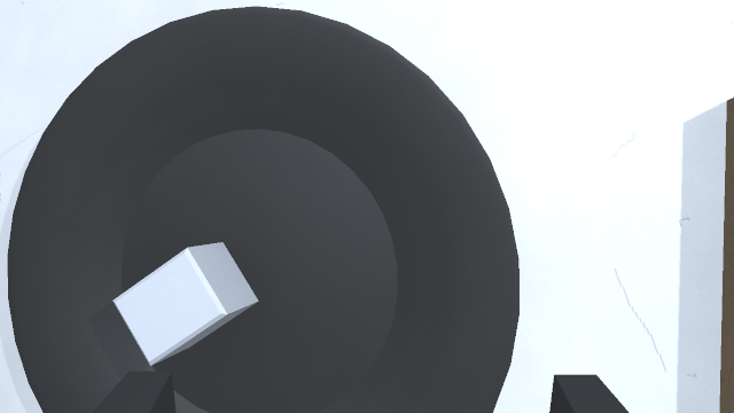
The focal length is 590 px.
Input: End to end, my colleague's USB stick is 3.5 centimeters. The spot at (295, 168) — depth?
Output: around 23.2 centimeters
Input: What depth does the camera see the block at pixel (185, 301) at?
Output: around 20.9 centimeters
